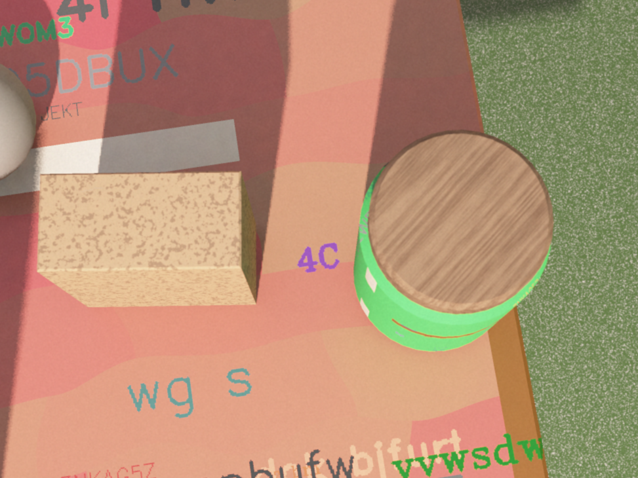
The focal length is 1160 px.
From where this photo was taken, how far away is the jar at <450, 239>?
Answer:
15.6 inches, roughly.
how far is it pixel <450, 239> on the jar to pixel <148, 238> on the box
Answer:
roughly 4.3 inches
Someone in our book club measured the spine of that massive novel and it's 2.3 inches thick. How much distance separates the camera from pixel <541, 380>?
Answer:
About 49.8 inches.
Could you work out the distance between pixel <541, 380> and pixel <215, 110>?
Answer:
Somewhere around 32.3 inches.
